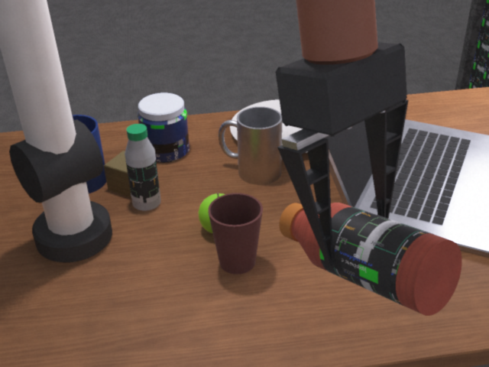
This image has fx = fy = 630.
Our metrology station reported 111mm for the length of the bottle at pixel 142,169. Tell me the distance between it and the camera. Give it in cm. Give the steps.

Actual size = 11.1 cm (your figure)
Edges: (136, 123), (147, 209)
Size in pixels = √((147 - 136)² + (209 - 123)²) = 87 px
Depth = focal length × actual size / size in pixels = 630 × 11.1 / 87 = 80.4 cm
